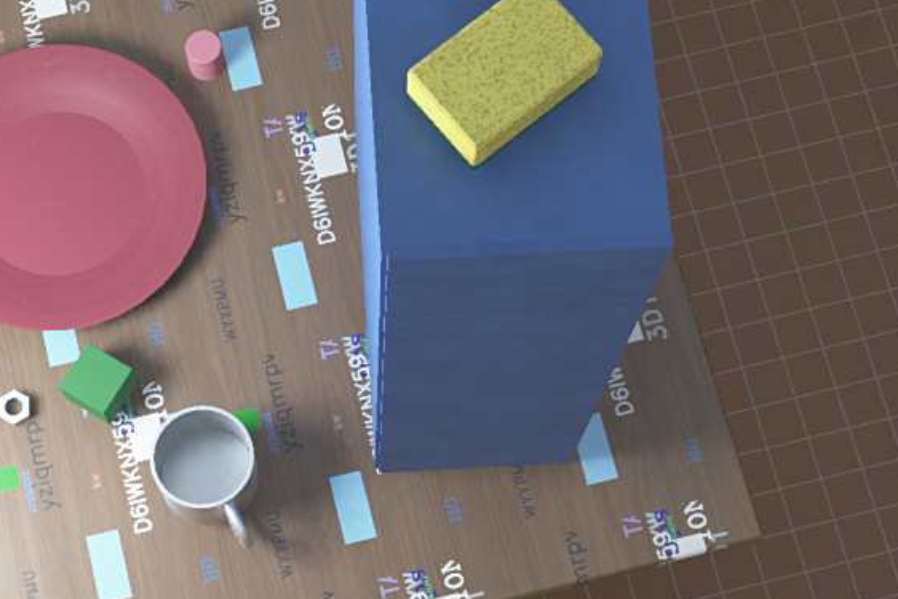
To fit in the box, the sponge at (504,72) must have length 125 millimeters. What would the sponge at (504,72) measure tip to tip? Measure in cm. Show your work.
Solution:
Distance from the camera ≈ 117.7 cm
Edges: (434, 125), (572, 19)
Size in the image = sqrt((572 - 434)^2 + (125 - 19)^2) = 174 px
Focal length ≈ 2080 px
Real size = distance from the camera * size in the image / focal length = 117.7 * 174 / 2080 = 9.8 cm
